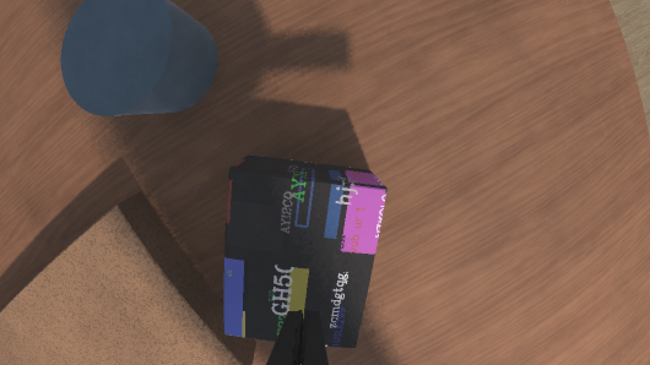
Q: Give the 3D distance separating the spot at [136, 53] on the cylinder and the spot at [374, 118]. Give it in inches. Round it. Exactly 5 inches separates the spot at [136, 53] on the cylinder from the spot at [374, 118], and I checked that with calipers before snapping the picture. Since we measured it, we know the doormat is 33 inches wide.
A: 5 inches
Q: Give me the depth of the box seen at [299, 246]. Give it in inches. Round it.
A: 6 inches
